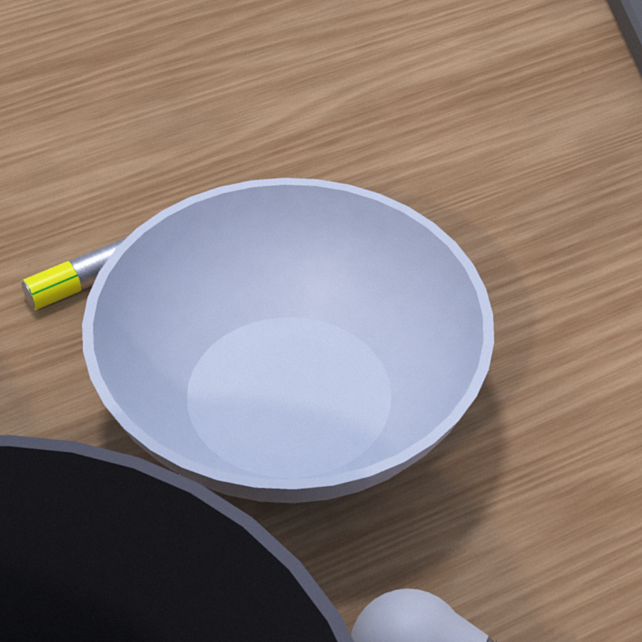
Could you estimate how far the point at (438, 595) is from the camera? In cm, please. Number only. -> 41.4
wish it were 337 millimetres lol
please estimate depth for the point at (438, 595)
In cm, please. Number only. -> 41.4
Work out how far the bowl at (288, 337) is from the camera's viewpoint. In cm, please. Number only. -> 47
